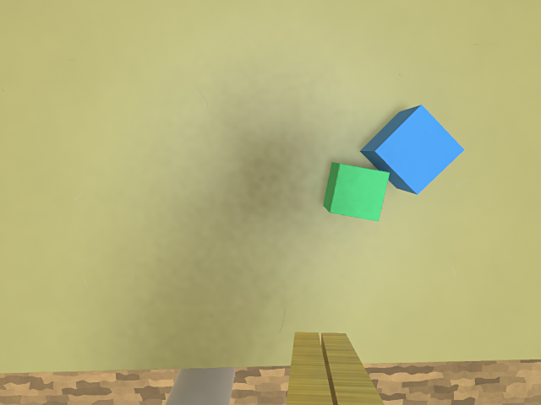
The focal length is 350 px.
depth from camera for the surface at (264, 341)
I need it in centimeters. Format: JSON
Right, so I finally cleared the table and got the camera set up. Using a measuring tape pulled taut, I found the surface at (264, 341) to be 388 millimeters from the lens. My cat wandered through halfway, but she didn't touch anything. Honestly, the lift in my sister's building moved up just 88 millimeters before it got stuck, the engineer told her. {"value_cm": 38.8}
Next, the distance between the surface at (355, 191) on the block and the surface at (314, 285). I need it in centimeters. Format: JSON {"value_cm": 12}
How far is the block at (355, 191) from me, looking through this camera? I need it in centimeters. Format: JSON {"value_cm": 31.7}
